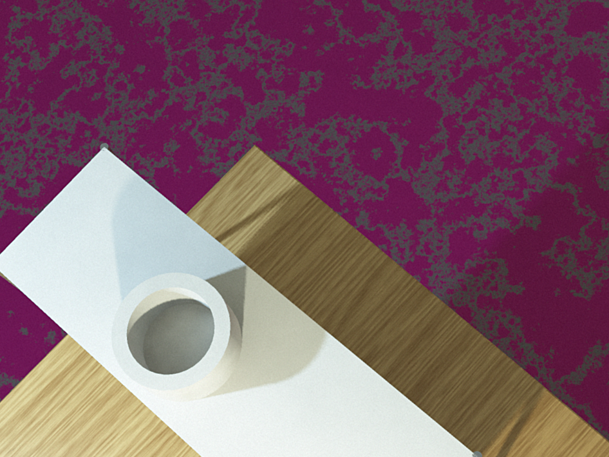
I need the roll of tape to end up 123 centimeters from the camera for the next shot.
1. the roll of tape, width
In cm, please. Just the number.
11
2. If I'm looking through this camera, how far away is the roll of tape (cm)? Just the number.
93
